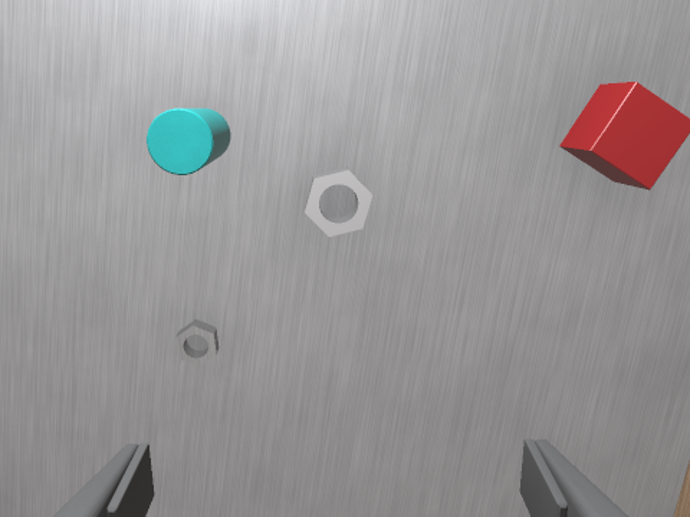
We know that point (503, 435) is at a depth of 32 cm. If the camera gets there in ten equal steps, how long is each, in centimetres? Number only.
3.2
